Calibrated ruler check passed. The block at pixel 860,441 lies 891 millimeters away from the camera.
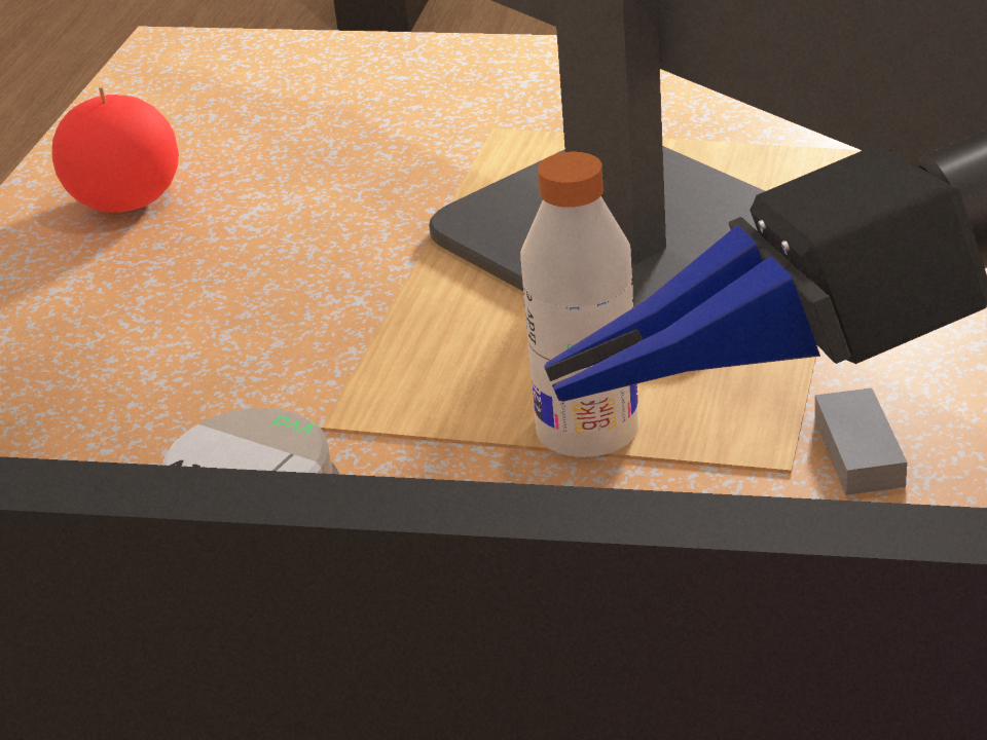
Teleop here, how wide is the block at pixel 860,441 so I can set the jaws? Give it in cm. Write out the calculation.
Depth ≈ 89.1 cm, as given
Edge pixels: (829, 454), (890, 428)
Size in the image = √((890 - 829)² + (454 - 428)²) = 66 px
Focal length ≈ 1810 px
Actual size = depth × size in the image / focal length = 89.1 × 66 / 1810 = 3.2 cm
